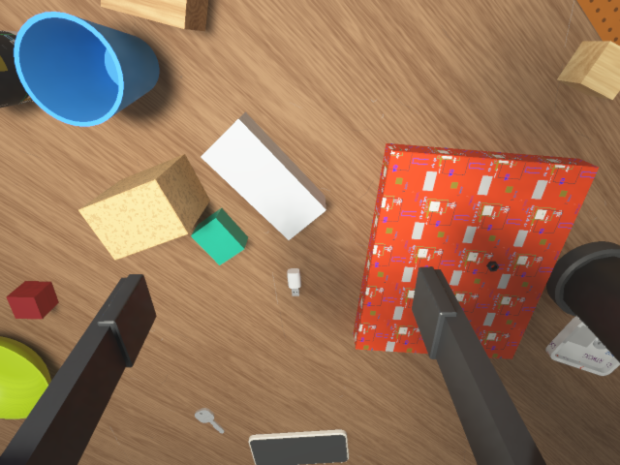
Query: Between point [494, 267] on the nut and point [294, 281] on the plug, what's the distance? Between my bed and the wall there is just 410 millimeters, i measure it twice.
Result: approximately 210 millimeters
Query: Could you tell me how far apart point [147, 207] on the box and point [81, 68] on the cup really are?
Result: approximately 120 millimeters
